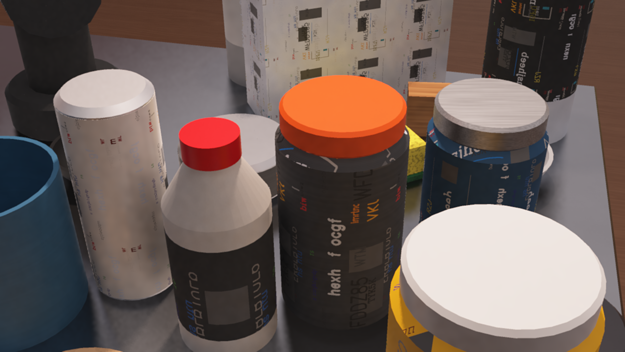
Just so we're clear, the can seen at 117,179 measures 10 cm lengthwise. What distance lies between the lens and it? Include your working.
Physical size = 10.0 cm, as given
Opposite edges: (97, 70), (150, 297)
Size in pixels = √((150 - 97)² + (297 - 70)²) = 233 px
Focal length ≈ 730 px
Depth = focal length × physical size / size in pixels = 730 × 10.0 / 233 = 31.3 cm
